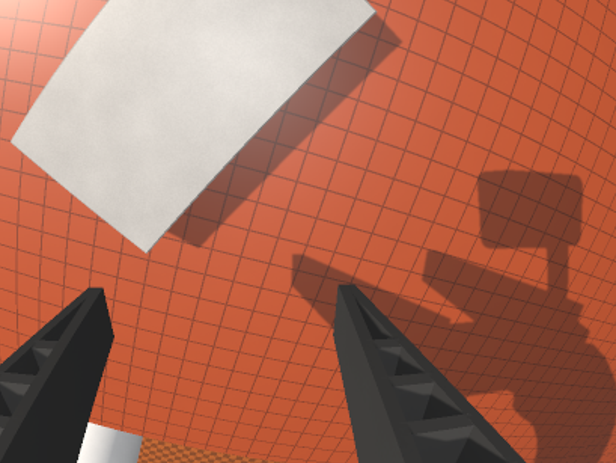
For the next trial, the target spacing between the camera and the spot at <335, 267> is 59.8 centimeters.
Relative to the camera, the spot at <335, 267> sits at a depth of 23.3 centimeters.
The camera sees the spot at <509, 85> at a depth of 20.3 centimeters.
